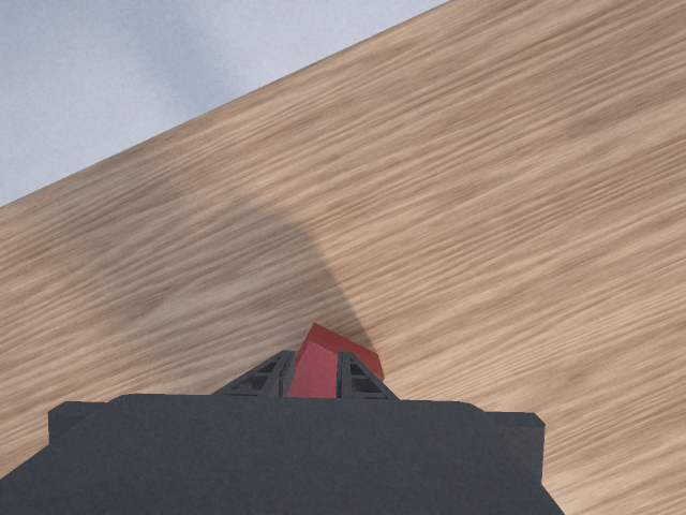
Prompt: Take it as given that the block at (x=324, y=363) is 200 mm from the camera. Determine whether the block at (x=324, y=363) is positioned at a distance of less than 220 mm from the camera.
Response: Yes.

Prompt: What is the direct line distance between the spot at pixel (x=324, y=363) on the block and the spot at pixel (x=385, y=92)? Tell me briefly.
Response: Straight line: 163 mm.

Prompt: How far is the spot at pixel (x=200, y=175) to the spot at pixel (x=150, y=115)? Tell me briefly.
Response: Straight line: 934 mm.

